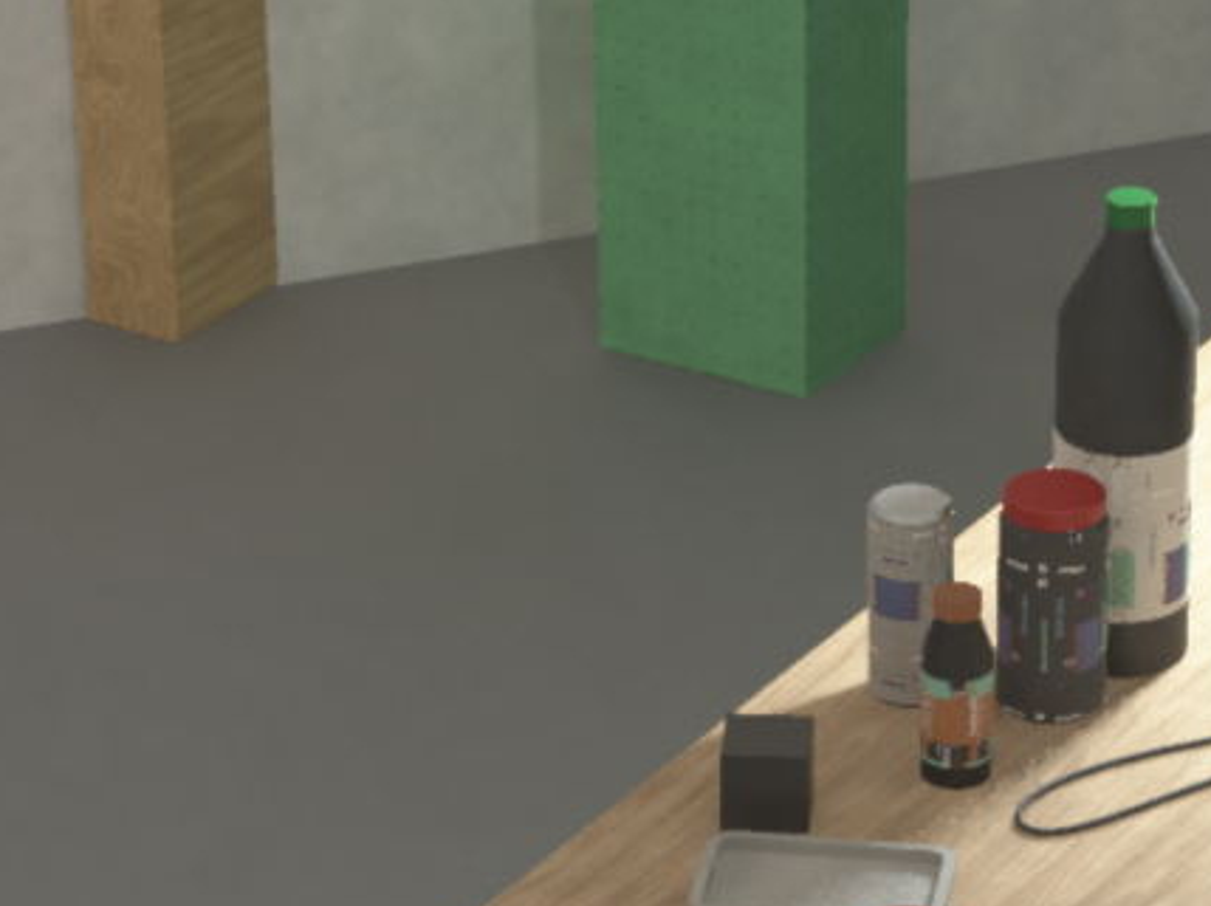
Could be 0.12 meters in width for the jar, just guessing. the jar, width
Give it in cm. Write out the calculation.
Distance from the camera ≈ 381.4 cm
Edges: (996, 595), (1106, 597)
Apparent size = √((1106 - 996)² + (597 - 595)²) = 110 px
Focal length ≈ 6180 px
Real size = distance from the camera × apparent size / focal length = 381.4 × 110 / 6180 = 6.8 cm
